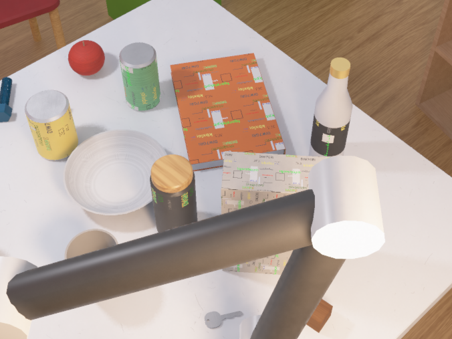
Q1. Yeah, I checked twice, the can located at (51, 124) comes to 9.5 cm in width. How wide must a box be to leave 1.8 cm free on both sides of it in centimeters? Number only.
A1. 13.1

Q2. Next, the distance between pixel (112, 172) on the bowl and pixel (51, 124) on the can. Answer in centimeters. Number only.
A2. 18

